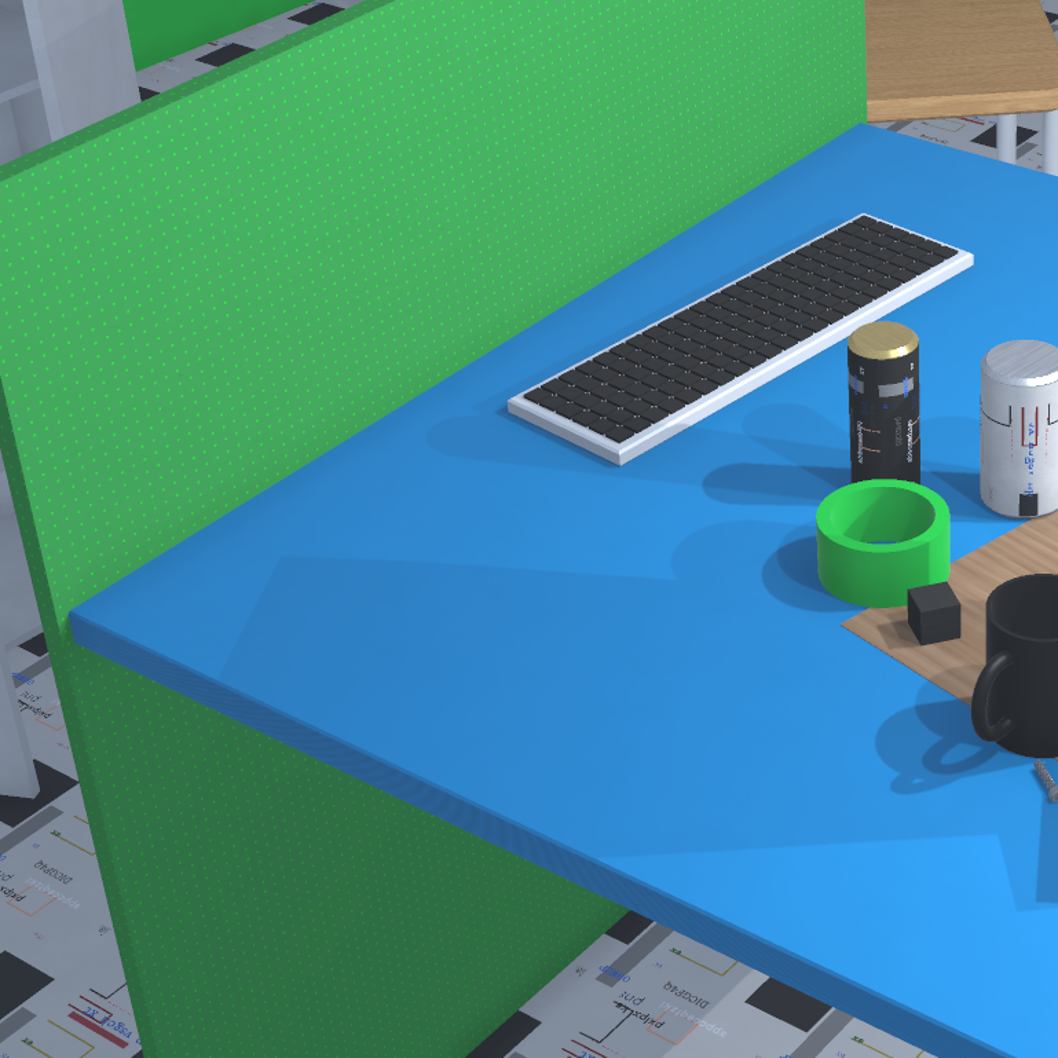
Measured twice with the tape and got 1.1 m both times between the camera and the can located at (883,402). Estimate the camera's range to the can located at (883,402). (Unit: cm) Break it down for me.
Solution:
Distance from the camera = 110.0 cm (your figure)
There's nothing to calculate: the depth is 110.0 cm.
